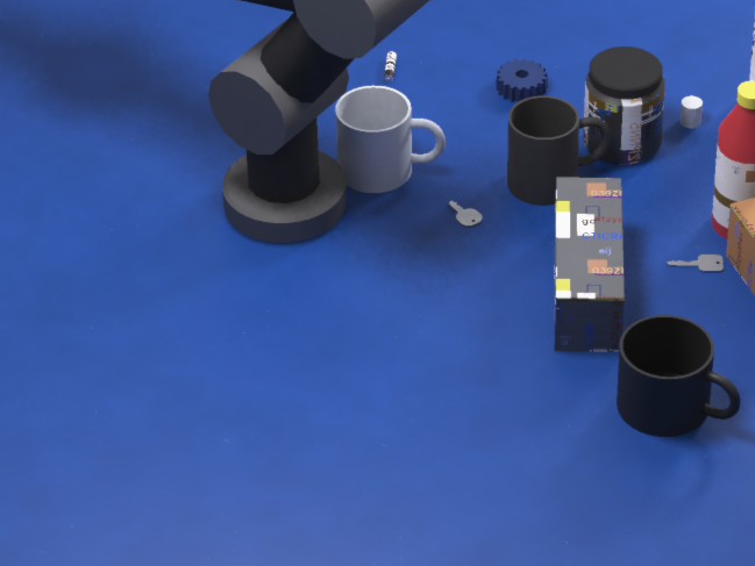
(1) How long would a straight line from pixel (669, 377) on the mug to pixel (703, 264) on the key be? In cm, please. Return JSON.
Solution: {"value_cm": 26}
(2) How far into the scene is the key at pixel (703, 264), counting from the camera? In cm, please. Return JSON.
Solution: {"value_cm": 283}
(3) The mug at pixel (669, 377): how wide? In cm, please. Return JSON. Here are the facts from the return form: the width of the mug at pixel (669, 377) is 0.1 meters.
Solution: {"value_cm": 10}
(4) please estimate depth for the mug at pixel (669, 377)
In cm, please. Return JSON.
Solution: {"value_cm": 258}
